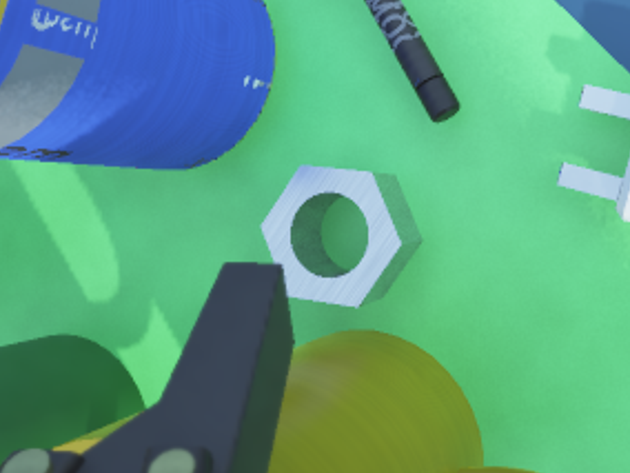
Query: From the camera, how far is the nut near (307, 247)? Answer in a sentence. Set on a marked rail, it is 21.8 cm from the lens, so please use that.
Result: No need to estimate: it's 21.8 cm.
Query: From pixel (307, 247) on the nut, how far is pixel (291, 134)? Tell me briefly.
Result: 3.9 cm
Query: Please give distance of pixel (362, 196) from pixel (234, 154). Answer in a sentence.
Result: I get 6 cm.
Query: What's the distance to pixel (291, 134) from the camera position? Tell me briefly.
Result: Depth: 23.1 cm.
